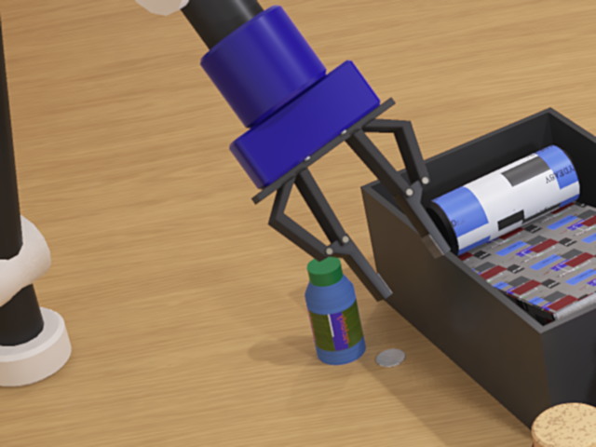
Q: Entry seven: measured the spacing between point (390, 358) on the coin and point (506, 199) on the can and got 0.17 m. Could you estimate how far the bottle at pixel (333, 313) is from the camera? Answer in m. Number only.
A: 1.89
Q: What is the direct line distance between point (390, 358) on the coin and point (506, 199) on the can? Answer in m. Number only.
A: 0.17
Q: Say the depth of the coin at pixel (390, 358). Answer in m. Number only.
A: 1.91
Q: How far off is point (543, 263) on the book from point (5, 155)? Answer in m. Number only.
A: 0.46
